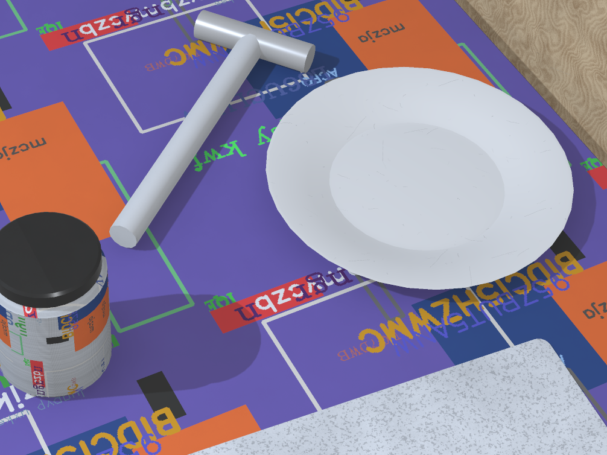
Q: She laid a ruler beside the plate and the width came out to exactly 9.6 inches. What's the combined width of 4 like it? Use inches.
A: That would be 38.4 inches.
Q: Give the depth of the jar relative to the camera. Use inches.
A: The camera is 39.2 inches from the jar.
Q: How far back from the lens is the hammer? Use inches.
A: 48.8 inches.
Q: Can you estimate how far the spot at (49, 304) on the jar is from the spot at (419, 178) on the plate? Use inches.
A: I get 14.4 inches.
